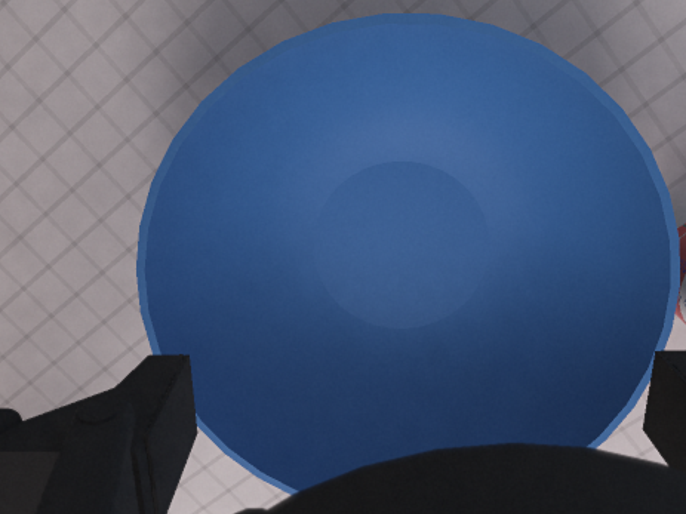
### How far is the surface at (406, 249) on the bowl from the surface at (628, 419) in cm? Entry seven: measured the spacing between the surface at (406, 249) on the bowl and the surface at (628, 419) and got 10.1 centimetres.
That's given as 10.1 centimetres.

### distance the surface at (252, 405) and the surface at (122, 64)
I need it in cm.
11.1 centimetres

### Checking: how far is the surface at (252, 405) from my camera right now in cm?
19.9 centimetres from the camera.

